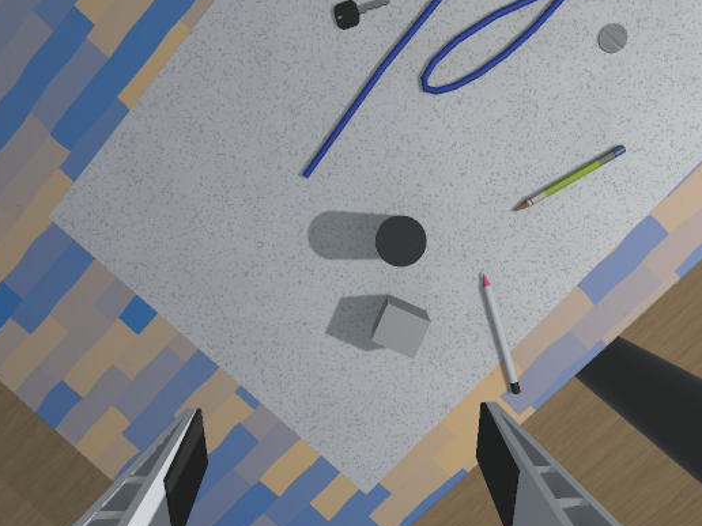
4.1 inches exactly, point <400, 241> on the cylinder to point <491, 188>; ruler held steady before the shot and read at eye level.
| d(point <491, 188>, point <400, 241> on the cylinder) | 4.1 inches |
